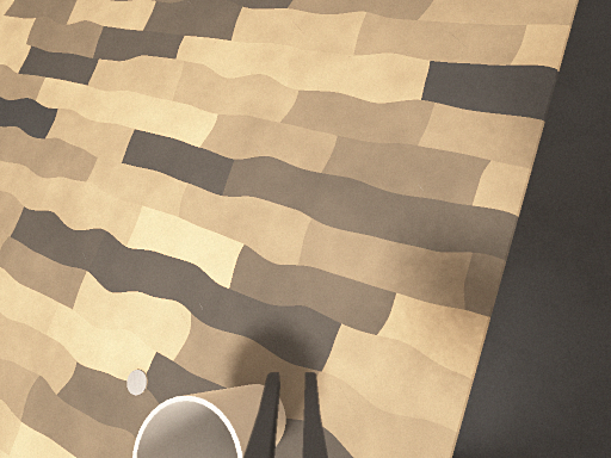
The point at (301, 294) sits 33cm from the camera.
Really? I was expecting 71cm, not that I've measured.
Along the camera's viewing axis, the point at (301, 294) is 33cm out.
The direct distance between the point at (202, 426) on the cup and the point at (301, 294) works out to 13cm.
